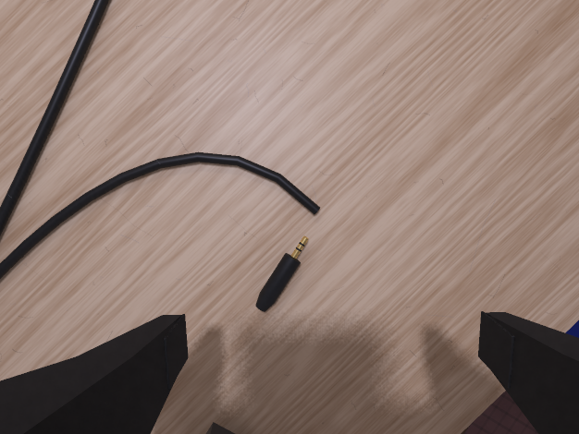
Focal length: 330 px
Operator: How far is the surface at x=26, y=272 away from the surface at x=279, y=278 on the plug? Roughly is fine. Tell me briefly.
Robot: roughly 14 centimeters
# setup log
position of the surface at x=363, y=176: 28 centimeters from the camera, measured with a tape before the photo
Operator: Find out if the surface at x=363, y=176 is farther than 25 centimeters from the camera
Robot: yes
